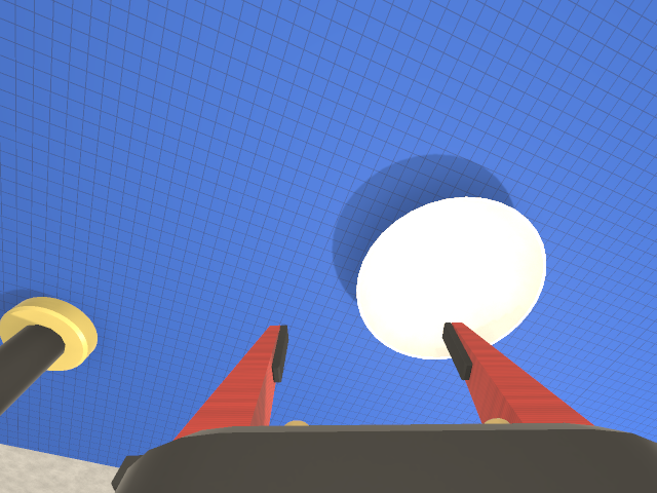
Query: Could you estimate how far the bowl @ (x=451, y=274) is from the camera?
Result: Depth: 13.4 in.
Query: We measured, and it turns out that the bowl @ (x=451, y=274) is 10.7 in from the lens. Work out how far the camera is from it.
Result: 10.7 in.
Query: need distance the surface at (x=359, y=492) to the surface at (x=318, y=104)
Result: 8.7 in
